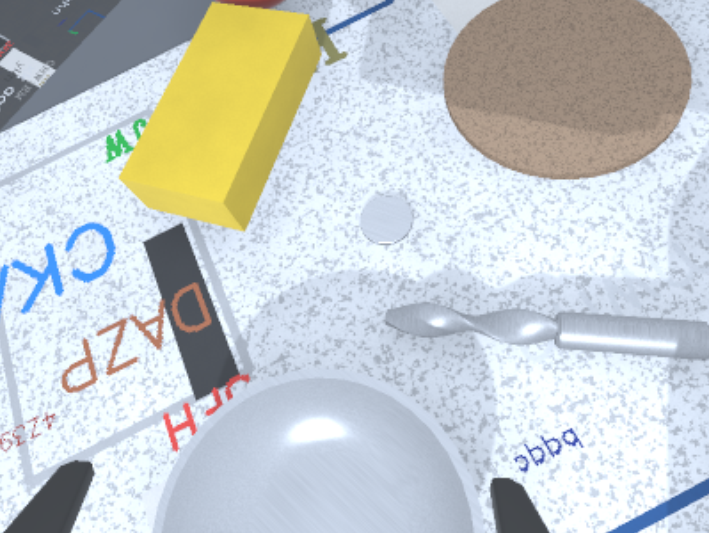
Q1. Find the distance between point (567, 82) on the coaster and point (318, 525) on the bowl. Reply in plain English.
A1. ~190 mm

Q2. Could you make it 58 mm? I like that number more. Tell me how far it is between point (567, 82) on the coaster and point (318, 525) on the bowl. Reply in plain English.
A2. About 190 mm.

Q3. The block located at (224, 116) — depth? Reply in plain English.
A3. It's roughly 254 mm from the lens.

